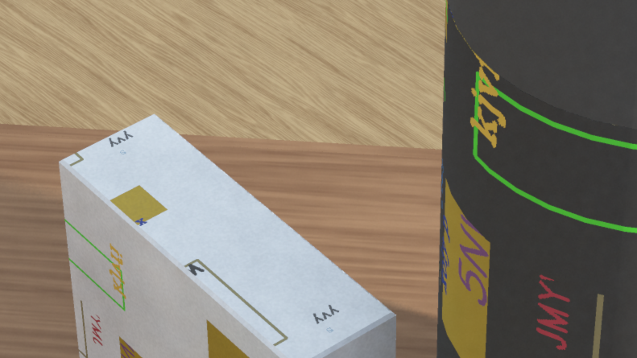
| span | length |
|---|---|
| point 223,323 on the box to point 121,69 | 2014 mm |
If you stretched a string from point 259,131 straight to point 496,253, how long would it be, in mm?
1973 mm
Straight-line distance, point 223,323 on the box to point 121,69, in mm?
2014 mm
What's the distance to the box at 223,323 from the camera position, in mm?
487 mm
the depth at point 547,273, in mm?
436 mm
